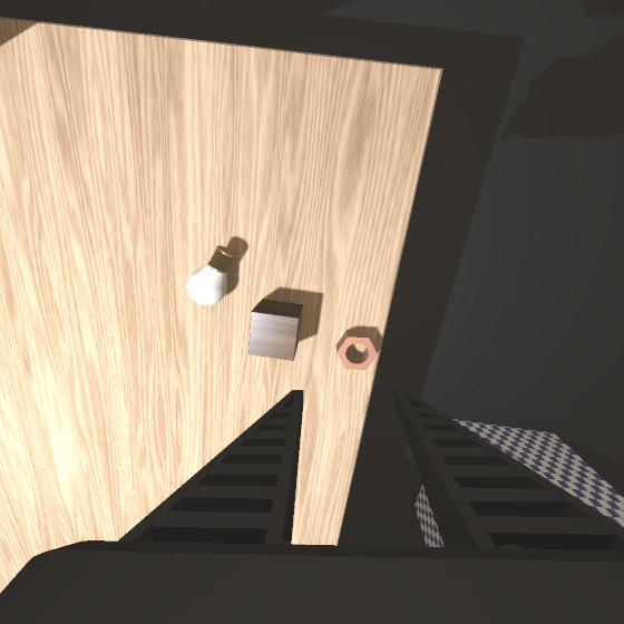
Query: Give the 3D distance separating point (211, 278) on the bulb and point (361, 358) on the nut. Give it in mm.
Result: About 151 millimetres apart.
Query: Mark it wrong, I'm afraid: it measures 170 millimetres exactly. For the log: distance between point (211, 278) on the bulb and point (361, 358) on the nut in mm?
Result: I get 170 millimetres.
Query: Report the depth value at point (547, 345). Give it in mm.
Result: The camera is 1282 millimetres from point (547, 345).
